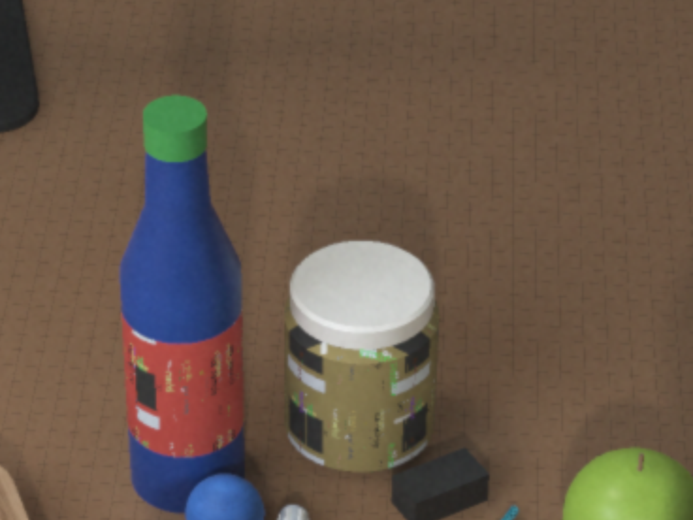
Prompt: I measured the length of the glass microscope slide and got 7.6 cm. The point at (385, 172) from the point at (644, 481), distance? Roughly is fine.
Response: ~36 cm

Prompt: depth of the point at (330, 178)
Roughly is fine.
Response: ~159 cm

